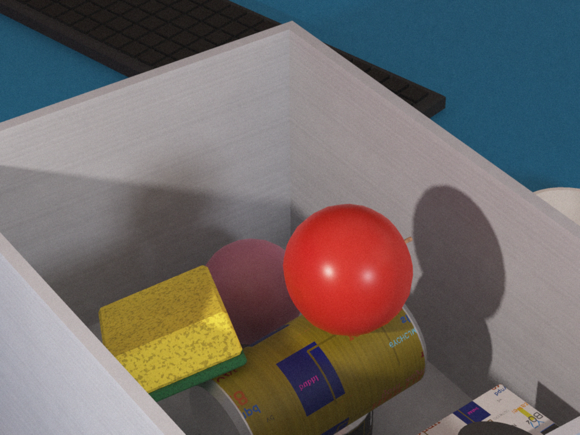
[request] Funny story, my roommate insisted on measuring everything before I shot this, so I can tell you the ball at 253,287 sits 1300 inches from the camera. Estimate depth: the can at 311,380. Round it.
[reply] 34 inches.
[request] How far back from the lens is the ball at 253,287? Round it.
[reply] I think there's been a mix-up: it looks like 39 inches, not 1300 inches.
